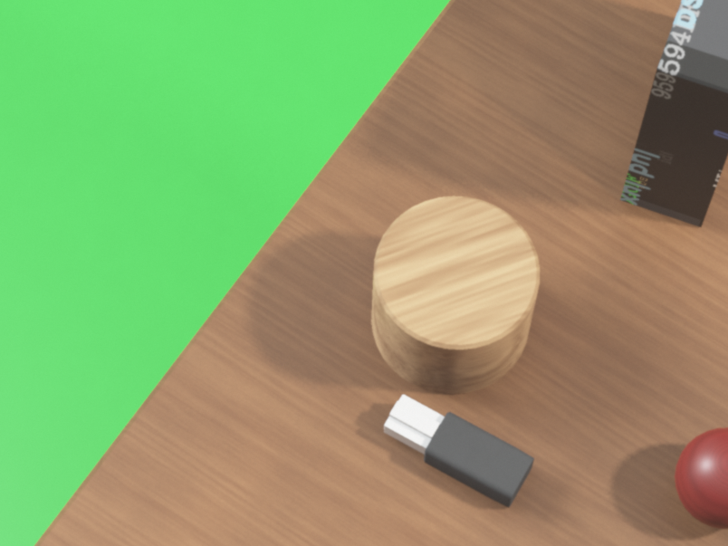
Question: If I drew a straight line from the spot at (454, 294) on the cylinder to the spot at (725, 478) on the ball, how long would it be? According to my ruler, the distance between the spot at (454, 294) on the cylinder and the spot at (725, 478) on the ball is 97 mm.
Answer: I get 97 mm.

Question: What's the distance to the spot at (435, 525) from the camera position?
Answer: The depth is 695 mm.

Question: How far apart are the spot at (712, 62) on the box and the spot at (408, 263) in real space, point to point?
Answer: Straight line: 108 mm.

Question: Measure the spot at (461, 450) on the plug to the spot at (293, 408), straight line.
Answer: It comes to 56 mm.

